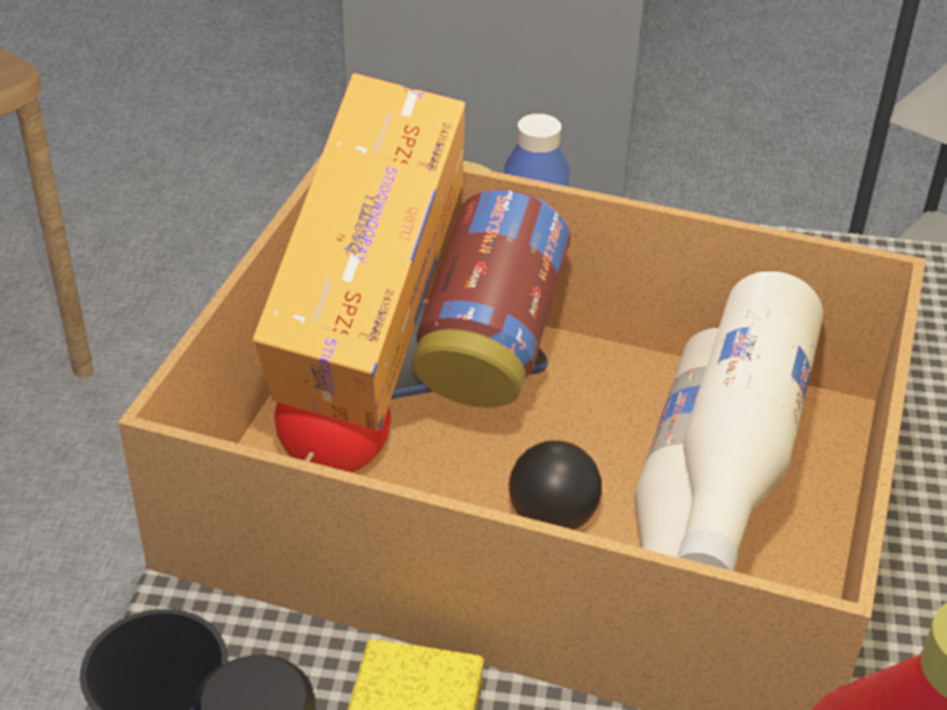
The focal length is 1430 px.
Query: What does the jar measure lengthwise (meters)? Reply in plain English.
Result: The true length of the jar, not its pixel size, is 0.133 m.
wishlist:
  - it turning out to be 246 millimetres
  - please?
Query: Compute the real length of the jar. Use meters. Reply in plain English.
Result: The longest visible dimension of the jar is 0.133 m.
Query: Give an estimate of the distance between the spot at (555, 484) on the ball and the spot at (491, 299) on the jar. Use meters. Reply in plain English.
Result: The direct distance between the spot at (555, 484) on the ball and the spot at (491, 299) on the jar works out to 0.114 m.
